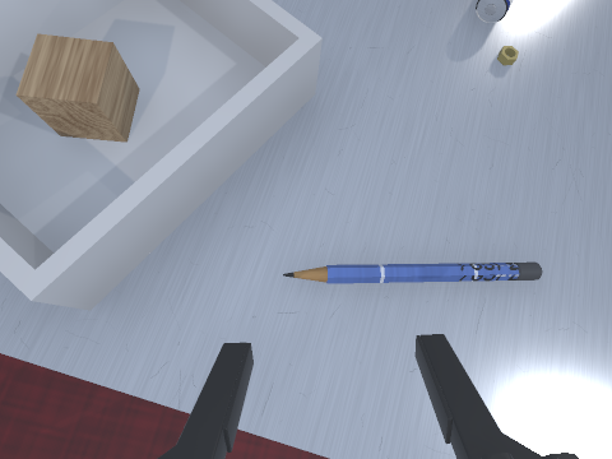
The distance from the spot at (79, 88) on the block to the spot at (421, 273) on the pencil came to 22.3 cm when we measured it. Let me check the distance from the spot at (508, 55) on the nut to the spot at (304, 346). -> roughly 28 cm
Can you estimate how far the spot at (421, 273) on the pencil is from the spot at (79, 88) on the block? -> 22.3 cm
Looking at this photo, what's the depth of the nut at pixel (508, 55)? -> roughly 29.3 cm
